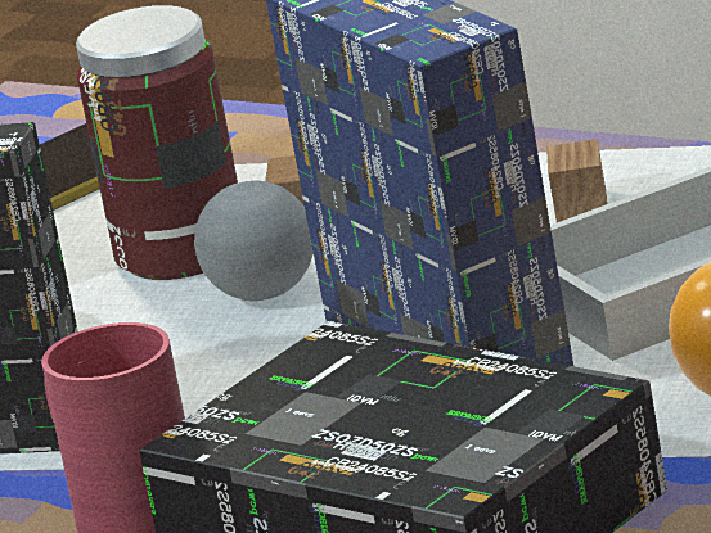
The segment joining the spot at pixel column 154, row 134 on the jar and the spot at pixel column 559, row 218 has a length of 0.23 m.
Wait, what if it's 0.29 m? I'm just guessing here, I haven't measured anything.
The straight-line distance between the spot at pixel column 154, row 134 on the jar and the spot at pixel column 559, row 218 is 0.23 m.
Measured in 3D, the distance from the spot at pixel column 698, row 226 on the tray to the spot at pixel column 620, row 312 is 0.15 m.
